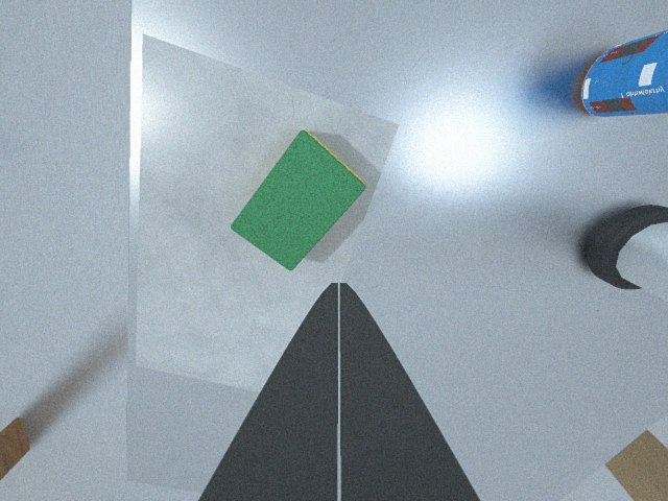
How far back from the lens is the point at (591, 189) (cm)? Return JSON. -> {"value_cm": 26.6}
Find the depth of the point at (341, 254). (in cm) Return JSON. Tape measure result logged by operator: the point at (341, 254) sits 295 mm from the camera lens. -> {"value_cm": 29.5}
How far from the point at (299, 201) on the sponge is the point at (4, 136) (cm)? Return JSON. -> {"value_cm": 154.5}
